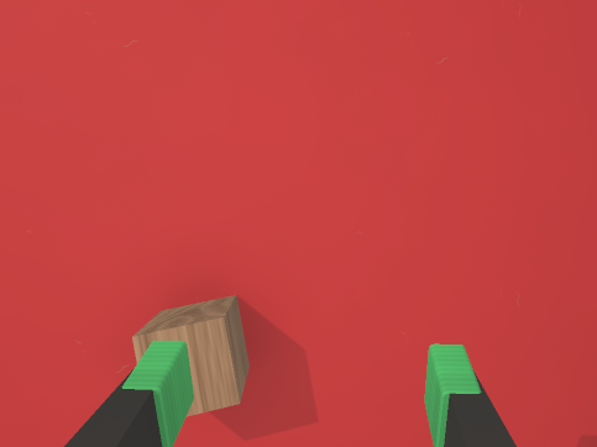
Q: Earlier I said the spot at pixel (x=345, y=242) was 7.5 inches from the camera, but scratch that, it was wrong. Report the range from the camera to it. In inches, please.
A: 9.1 inches
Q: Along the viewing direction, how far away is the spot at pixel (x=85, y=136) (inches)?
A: 8.9 inches
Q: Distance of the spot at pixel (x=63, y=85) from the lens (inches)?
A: 8.8 inches
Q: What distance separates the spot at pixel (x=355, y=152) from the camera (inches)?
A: 8.9 inches
